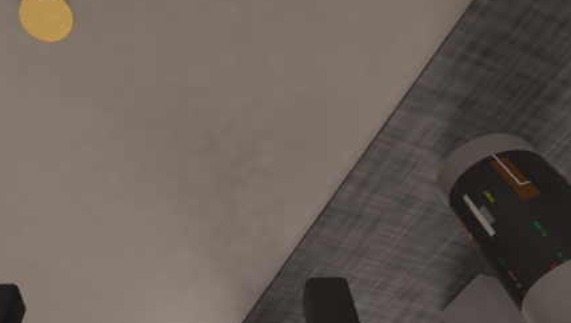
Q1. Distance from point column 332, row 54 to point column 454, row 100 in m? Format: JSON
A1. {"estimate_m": 0.073}

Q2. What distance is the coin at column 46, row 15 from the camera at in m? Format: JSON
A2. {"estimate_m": 0.182}

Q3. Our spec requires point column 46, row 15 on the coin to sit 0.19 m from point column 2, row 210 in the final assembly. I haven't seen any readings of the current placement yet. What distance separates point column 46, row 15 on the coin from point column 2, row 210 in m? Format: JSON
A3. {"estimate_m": 0.127}

